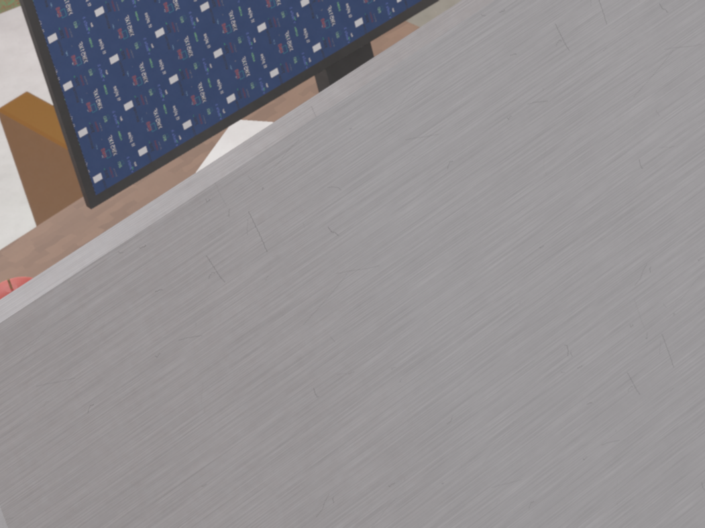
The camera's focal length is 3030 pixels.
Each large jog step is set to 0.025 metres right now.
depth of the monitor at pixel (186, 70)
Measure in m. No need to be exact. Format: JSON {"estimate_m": 2.8}
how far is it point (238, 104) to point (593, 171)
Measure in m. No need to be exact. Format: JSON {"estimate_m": 0.7}
